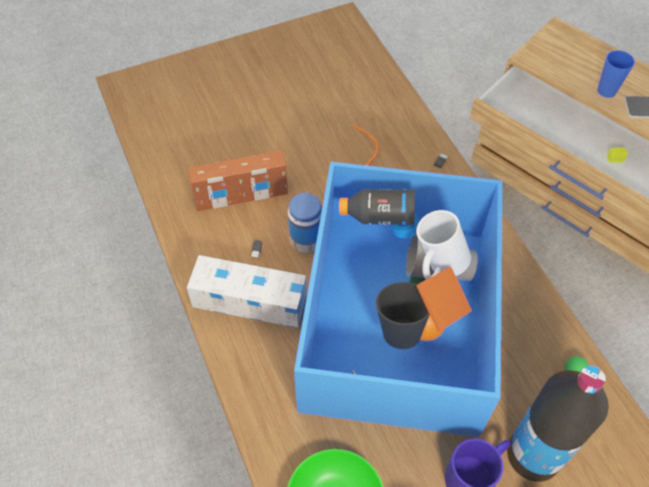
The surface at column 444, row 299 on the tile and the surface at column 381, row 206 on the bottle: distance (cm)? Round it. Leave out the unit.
20
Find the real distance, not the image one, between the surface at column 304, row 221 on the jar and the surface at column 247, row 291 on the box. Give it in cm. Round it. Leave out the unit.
16
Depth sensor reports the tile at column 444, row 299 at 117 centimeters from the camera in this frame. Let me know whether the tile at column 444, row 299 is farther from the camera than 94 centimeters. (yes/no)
Yes
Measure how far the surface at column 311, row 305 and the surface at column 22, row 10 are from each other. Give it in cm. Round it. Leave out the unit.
217
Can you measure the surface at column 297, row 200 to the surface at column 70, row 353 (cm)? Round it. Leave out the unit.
100
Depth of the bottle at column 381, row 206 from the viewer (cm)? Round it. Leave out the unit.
126
